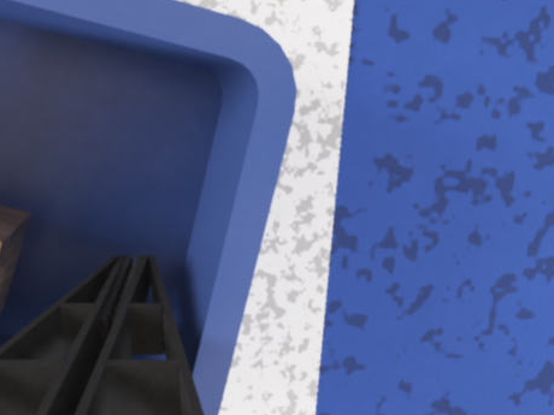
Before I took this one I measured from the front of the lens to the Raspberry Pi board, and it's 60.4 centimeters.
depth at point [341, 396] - 17 centimeters
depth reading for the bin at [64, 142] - 13 centimeters
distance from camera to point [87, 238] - 13.6 centimeters
